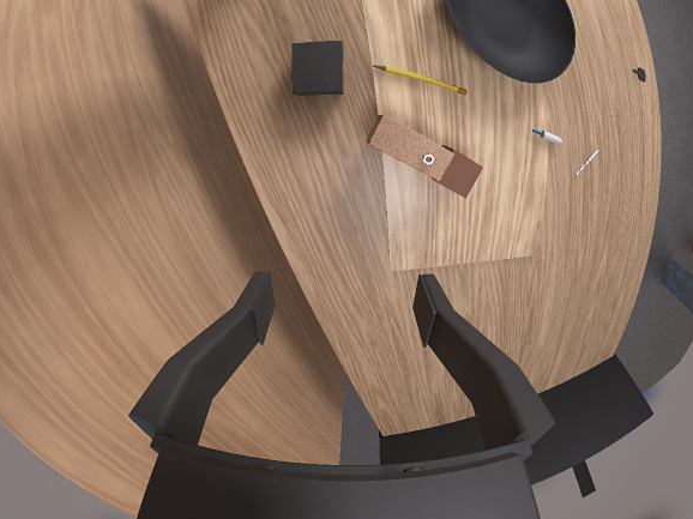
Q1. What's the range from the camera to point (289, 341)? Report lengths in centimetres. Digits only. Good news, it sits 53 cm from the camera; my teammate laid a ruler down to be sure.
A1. 53

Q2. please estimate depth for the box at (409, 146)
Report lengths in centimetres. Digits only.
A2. 21.9

